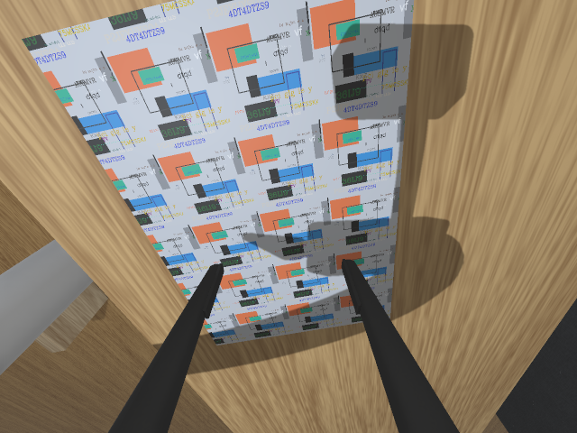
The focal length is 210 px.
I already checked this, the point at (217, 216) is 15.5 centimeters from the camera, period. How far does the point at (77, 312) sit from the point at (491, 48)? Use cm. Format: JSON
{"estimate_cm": 153.9}
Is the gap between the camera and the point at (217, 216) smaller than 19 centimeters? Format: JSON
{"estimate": true}
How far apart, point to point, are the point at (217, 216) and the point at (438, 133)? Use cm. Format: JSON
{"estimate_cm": 15.5}
